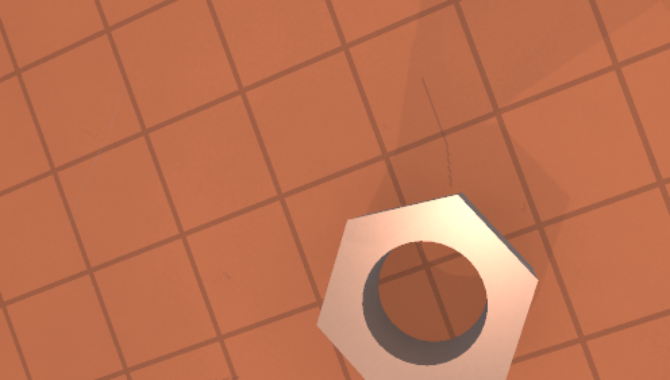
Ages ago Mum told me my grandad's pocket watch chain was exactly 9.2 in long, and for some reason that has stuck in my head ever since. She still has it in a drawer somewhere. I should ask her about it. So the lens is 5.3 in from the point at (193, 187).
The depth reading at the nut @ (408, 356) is 4.5 in.
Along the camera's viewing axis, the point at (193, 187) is 5.3 in out.
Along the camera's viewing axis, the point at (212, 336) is 5.3 in out.
